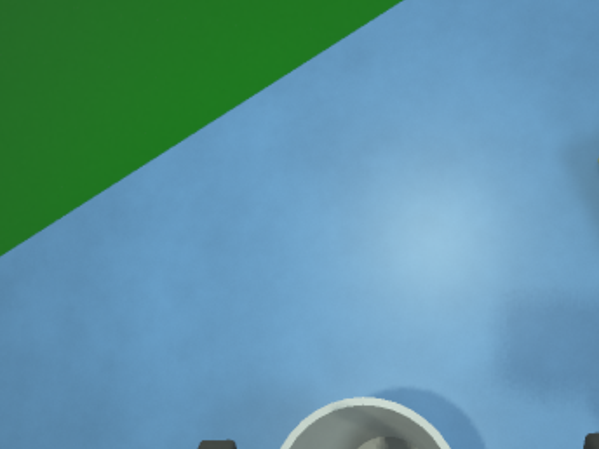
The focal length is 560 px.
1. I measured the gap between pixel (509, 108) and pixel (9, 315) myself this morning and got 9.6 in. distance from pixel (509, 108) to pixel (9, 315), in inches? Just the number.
9.6
